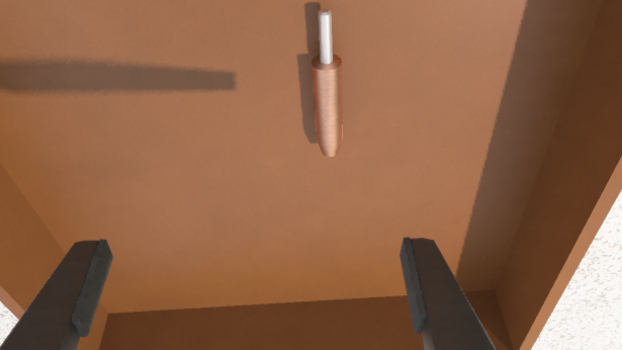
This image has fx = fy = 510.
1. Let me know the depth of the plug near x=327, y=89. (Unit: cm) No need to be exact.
Roughly 17 cm.
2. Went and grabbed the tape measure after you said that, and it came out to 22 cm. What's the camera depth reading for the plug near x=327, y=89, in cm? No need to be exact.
22 cm.
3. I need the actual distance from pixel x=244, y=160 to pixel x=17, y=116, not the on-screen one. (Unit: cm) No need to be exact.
Roughly 11 cm.
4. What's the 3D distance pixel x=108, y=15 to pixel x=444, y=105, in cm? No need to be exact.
Roughly 16 cm.
